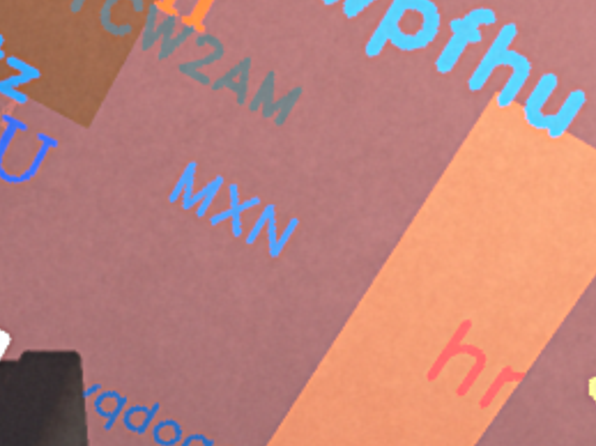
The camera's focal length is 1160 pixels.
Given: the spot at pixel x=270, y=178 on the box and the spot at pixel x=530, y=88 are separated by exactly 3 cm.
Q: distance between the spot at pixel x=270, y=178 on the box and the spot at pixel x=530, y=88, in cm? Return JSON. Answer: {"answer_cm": 3}
